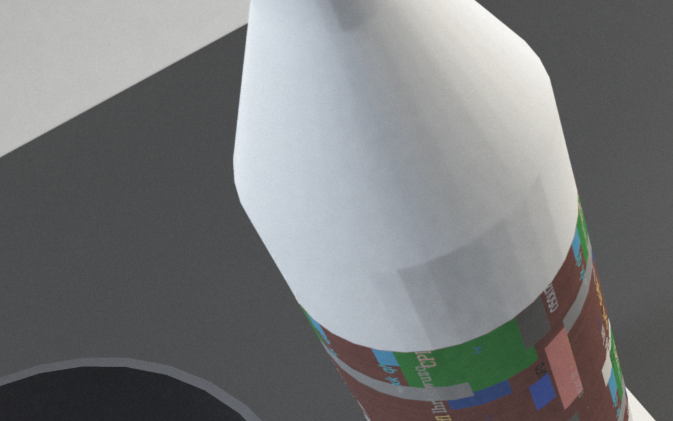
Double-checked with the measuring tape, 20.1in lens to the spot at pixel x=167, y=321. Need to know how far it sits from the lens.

20.1in.

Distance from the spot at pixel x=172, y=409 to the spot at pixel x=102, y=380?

Approx. 0.9in.

